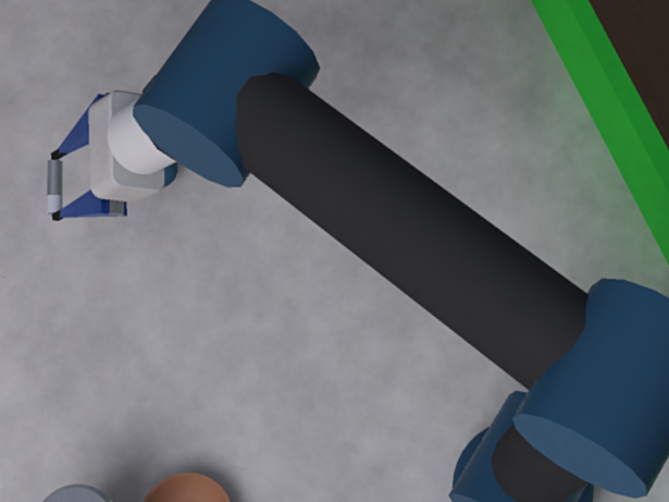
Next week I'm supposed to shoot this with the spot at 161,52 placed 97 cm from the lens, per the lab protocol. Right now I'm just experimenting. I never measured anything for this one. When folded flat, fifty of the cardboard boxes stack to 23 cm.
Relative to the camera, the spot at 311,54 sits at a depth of 115 cm.
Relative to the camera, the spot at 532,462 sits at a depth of 114 cm.
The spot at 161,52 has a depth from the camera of 161 cm.
